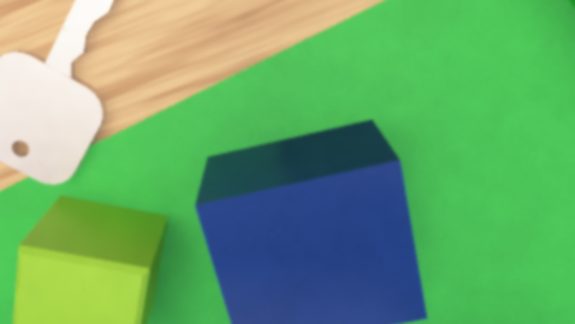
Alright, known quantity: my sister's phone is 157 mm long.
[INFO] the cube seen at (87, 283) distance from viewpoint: 107 mm
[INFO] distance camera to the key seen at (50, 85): 116 mm
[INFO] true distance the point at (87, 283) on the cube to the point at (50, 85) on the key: 43 mm
